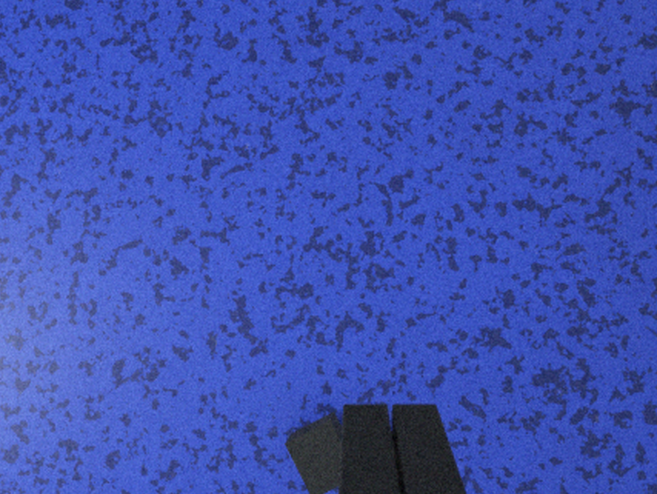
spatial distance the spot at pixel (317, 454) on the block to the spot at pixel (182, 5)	0.37m.
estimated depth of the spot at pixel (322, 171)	0.44m.
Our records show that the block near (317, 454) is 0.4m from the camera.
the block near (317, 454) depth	0.4m.
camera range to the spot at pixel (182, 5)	0.45m.
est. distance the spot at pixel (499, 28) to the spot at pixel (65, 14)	0.36m.
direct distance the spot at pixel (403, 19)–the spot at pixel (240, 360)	0.3m.
